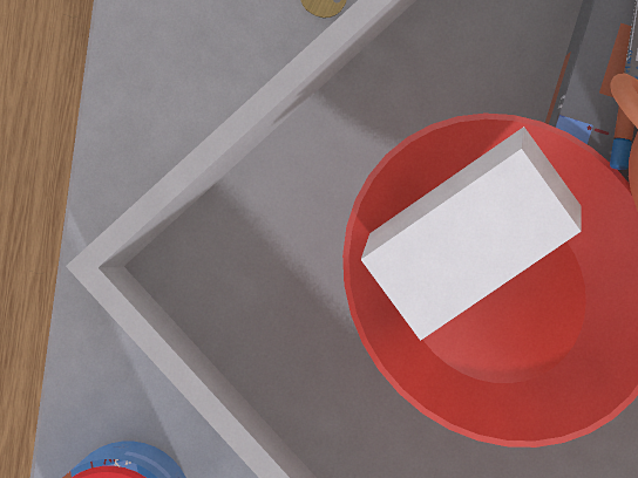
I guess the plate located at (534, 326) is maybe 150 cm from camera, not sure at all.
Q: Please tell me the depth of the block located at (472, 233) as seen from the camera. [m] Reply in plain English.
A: Seen from the camera, the block located at (472, 233) lies at a depth of 1.22 metres.
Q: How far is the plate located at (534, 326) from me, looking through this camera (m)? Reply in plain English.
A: The camera is separated from the plate located at (534, 326) by 1.3 metres.
